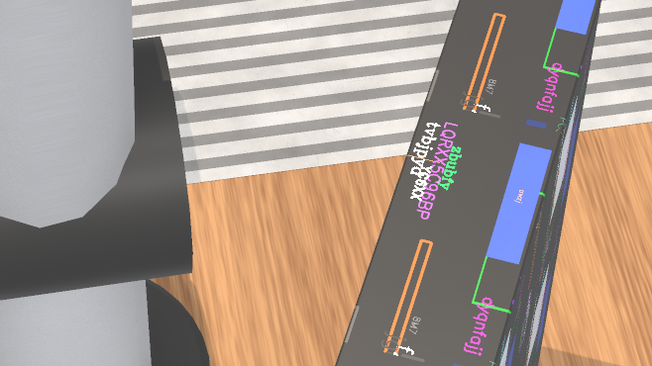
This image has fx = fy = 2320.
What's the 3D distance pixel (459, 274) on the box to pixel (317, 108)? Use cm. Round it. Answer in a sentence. As the crow flies, pixel (459, 274) on the box to pixel (317, 108) is 136 centimeters.
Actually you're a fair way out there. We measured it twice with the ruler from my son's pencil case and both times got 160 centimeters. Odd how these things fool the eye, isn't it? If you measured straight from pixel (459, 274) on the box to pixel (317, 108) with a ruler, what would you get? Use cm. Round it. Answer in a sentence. From pixel (459, 274) on the box to pixel (317, 108) it is 160 centimeters.
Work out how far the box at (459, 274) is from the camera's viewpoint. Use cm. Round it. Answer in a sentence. The depth of the box at (459, 274) is 95 centimeters.
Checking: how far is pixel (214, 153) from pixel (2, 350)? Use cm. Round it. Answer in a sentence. The segment joining pixel (214, 153) and pixel (2, 350) has a length of 132 centimeters.
